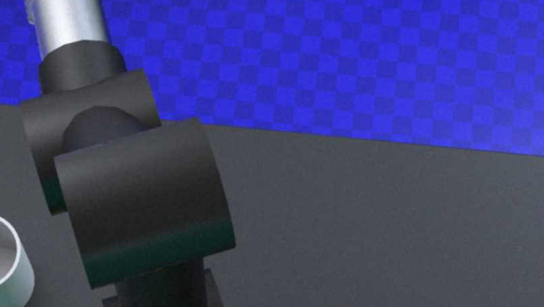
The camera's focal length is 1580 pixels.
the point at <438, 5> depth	245.7 cm
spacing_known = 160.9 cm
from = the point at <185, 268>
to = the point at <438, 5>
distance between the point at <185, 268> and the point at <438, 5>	160.9 cm
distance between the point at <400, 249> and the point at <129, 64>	106.2 cm
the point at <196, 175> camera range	104.7 cm
